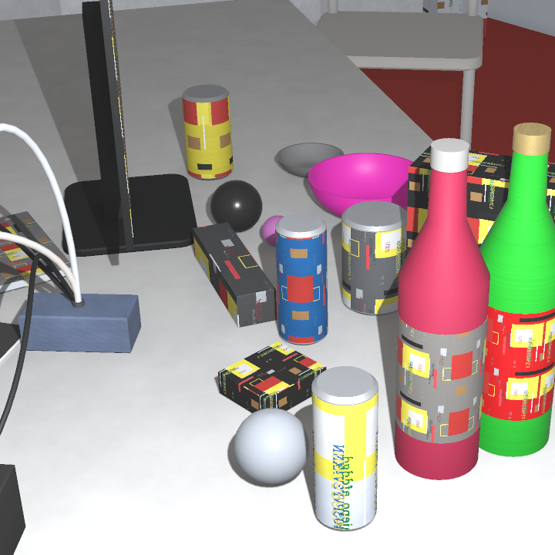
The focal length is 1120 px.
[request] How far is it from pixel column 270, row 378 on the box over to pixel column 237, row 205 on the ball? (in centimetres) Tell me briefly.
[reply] Just about 36.2 cm.
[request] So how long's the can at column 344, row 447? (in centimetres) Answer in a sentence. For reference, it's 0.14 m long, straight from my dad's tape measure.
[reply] That's given as 14 cm.
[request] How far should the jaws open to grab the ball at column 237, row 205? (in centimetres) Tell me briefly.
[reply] 6.5 cm
